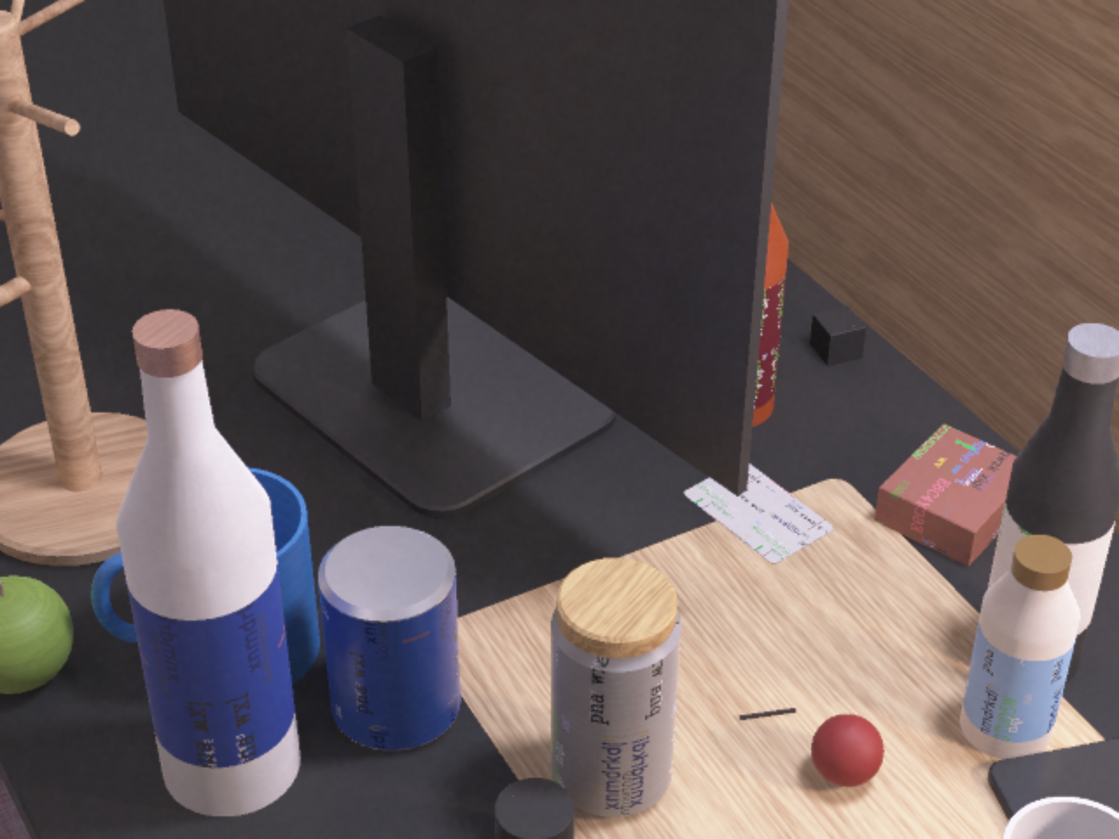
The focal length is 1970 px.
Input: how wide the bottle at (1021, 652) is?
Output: Looks like 5 centimetres.
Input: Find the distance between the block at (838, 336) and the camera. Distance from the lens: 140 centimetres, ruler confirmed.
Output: It's 140 centimetres, as stated.
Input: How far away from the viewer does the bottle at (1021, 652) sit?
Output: The camera is 107.4 centimetres from the bottle at (1021, 652).
